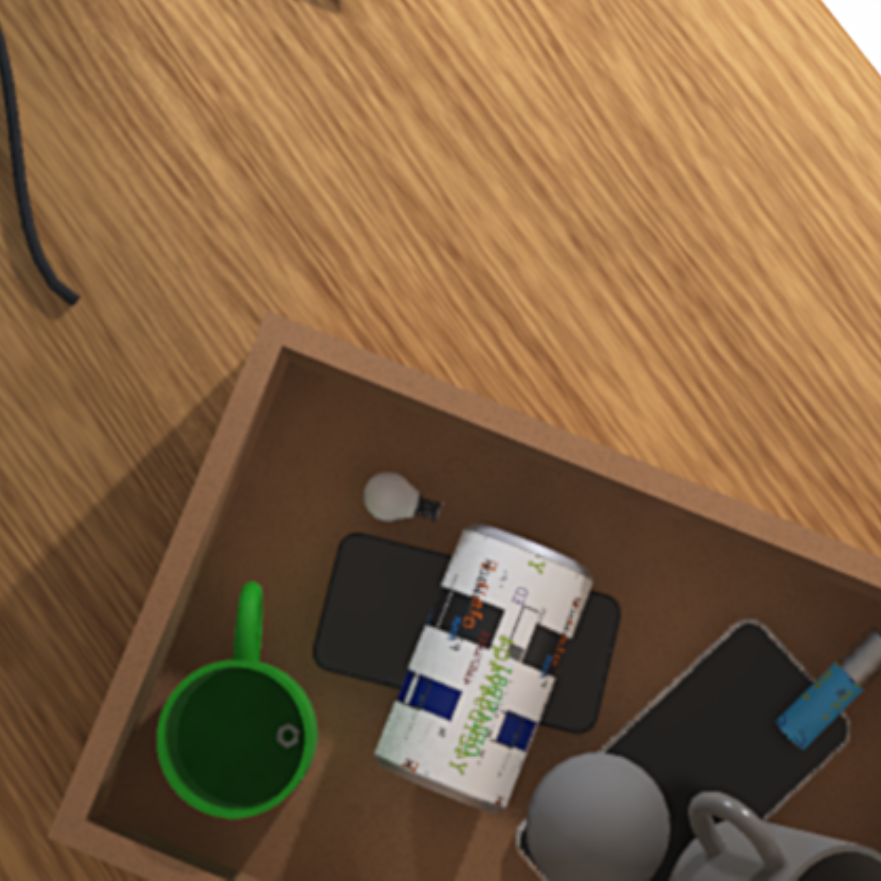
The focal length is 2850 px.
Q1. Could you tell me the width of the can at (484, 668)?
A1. ~0.06 m

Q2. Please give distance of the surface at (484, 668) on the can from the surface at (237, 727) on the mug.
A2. ~0.14 m

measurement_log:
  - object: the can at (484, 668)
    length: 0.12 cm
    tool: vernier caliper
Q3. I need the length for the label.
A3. I think there's been a mix-up: it looks like 0.12 m, not 0.12 cm.

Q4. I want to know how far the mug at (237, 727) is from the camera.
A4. ~1.37 m

